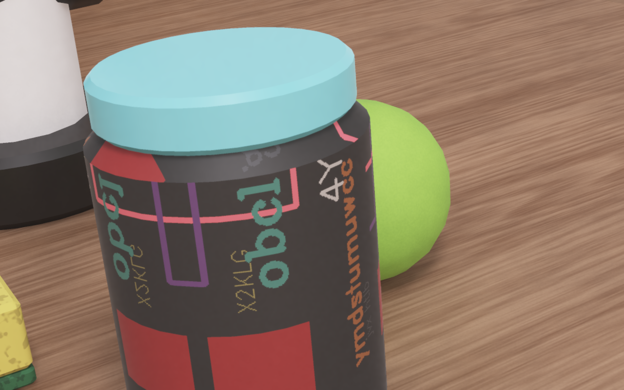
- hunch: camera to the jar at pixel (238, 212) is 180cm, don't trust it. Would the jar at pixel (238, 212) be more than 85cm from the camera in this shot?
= No.
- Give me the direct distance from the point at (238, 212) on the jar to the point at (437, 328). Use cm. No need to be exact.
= 13
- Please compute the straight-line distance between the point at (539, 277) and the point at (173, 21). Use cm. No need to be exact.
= 54
